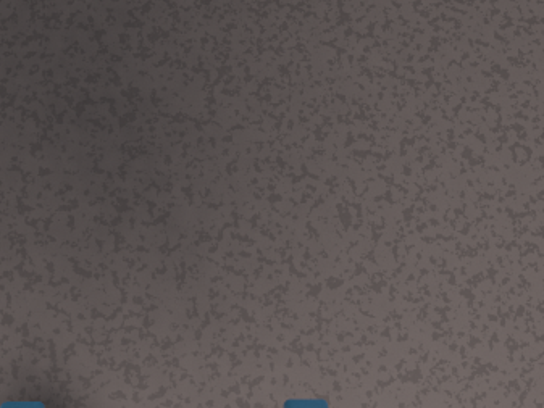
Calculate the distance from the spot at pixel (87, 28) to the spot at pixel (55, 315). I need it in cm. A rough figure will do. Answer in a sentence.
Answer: The distance from the spot at pixel (87, 28) to the spot at pixel (55, 315) is 6 cm.
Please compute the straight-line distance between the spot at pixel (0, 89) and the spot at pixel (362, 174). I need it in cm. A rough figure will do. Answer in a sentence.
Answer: Measured in 3D, the distance from the spot at pixel (0, 89) to the spot at pixel (362, 174) is 7 cm.
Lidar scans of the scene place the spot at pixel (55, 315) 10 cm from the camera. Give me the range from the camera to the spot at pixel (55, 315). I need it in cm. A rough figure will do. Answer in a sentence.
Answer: The spot at pixel (55, 315) has a depth from the camera of 10 cm.
